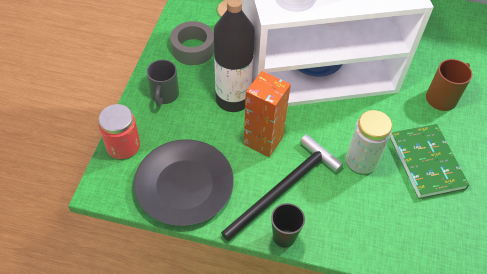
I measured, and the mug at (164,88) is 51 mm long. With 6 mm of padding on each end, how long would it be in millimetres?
63 mm
